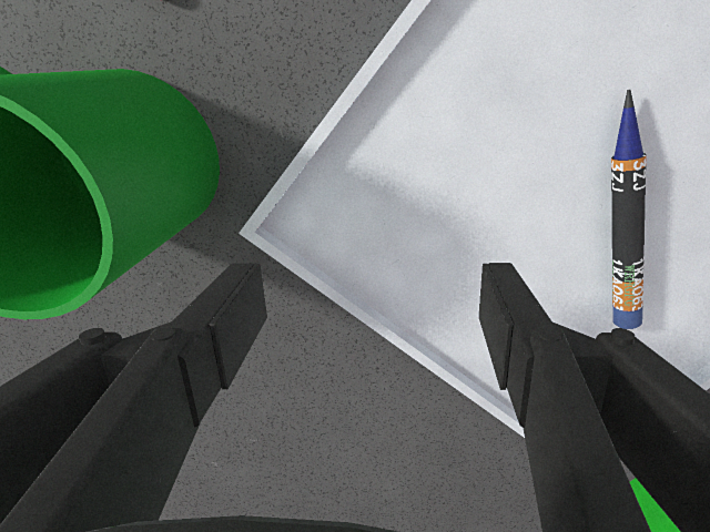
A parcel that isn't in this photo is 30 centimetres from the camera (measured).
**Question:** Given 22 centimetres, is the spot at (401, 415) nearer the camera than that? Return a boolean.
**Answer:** False

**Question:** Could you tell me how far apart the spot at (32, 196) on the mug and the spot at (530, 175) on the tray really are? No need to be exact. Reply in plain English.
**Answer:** Measured point to point, the spot at (32, 196) on the mug and the spot at (530, 175) on the tray are 21 centimetres apart.

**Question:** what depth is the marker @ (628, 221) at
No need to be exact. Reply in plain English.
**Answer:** The marker @ (628, 221) has a depth from the camera of 19 centimetres.

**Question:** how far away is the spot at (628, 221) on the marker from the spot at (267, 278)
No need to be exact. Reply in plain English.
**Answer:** Straight-line distance, the spot at (628, 221) on the marker to the spot at (267, 278): 17 centimetres.

